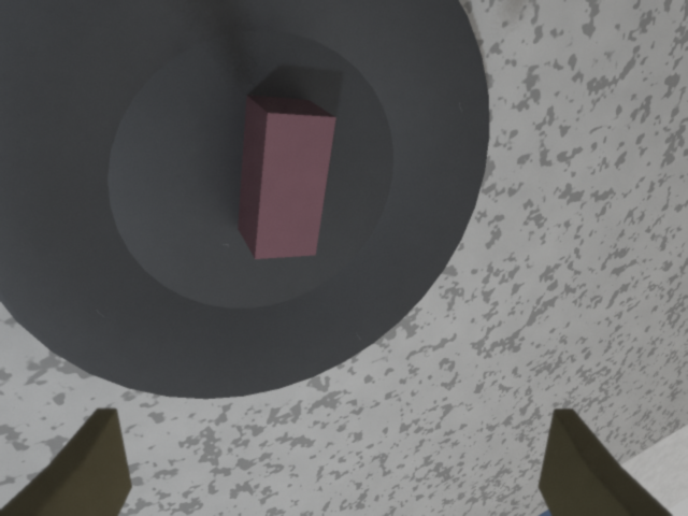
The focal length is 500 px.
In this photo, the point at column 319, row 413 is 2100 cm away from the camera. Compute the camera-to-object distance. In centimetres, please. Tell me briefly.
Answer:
It looks closer to 38 cm, so I'd double-check that 2100 cm.
